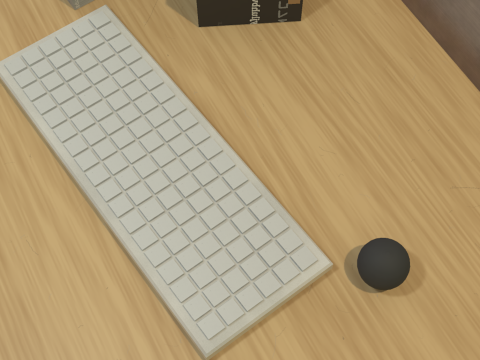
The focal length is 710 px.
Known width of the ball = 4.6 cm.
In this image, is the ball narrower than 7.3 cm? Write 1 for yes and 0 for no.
1
